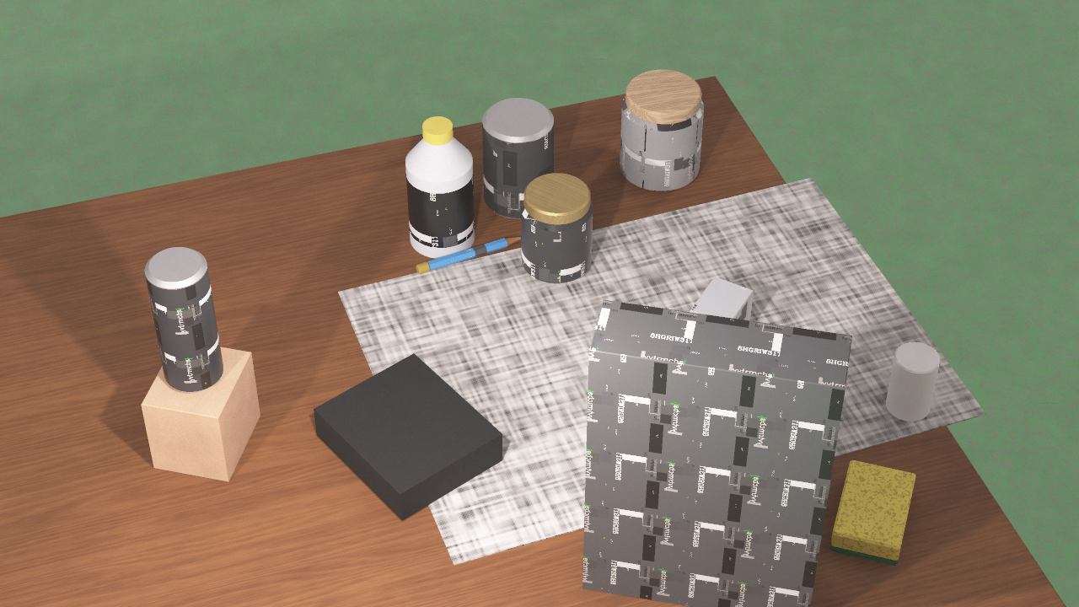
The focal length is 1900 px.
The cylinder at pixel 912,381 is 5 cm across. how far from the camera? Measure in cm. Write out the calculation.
Actual size ≈ 5.0 cm (as stated)
Endpoints: (890, 377), (934, 386)
Apparent size = √((934 - 890)² + (386 - 377)²) = 45 px
Depth = focal length · actual size / apparent size = 1900 · 5.0 / 45 = 211.1 cm
